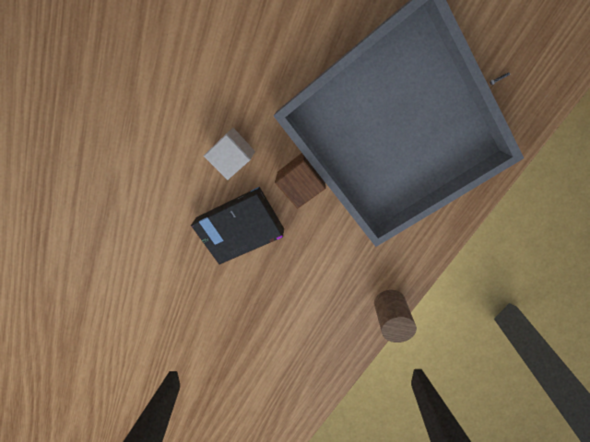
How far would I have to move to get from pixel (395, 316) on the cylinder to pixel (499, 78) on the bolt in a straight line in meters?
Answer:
0.262 meters.
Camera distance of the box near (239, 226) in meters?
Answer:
0.357 meters.
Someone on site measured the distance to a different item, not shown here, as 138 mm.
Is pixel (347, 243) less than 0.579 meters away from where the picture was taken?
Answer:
Yes.
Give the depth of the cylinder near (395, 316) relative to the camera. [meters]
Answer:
0.374 meters.
